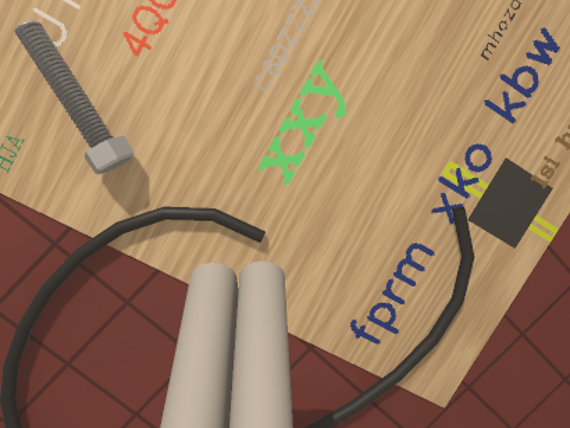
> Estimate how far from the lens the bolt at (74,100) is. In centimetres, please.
About 13.7 centimetres from the camera.
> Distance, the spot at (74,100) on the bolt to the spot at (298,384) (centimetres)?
Approximately 16.1 centimetres.
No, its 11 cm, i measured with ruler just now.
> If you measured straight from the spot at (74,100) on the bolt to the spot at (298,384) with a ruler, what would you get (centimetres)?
Straight line: 11 centimetres.
